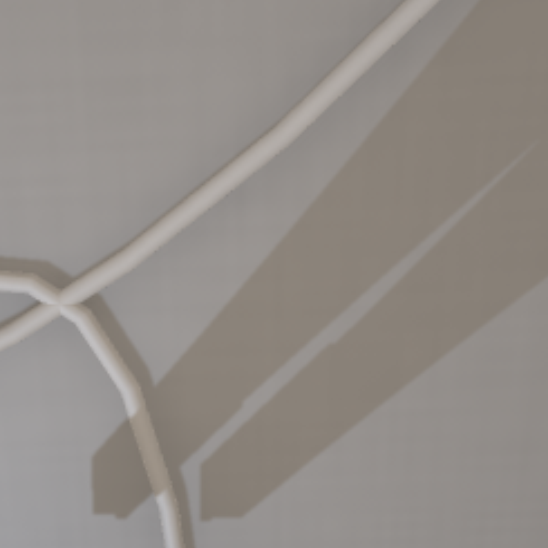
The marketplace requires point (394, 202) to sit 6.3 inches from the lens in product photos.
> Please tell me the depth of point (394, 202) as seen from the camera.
Approximately 4.9 inches
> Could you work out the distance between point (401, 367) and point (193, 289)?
Approximately 1.8 inches
